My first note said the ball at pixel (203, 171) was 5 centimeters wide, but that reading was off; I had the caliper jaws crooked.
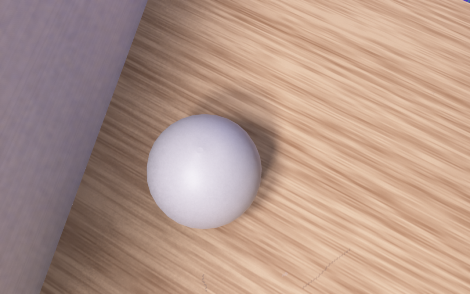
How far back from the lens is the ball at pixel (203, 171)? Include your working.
Real span ≈ 5.4 cm
Edges: (146, 165), (260, 177)
Apparent span = √((260 − 146)² + (177 − 165)²) = 115 px
Focal length ≈ 410 px
Distance from the camera = focal length × real span / apparent span = 410 × 5.4 / 115 = 19.3 cm
